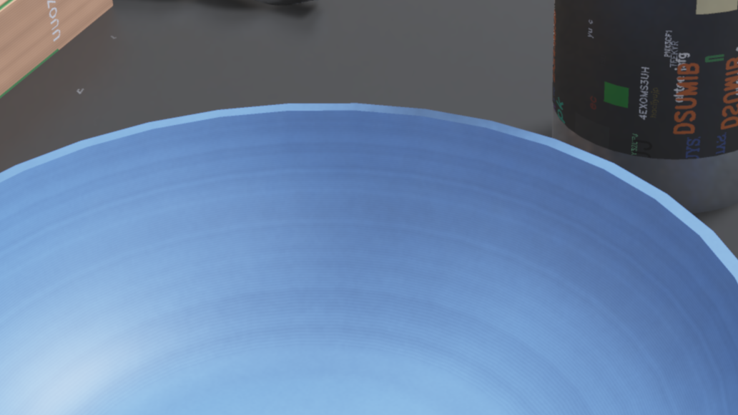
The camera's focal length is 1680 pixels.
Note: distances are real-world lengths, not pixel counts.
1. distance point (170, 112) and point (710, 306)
180 mm.
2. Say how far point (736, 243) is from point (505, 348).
73 mm.
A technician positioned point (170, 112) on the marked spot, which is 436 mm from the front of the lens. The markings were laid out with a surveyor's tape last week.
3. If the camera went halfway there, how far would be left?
218 mm.
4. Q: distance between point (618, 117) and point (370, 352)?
83 mm.
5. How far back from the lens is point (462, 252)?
346 mm.
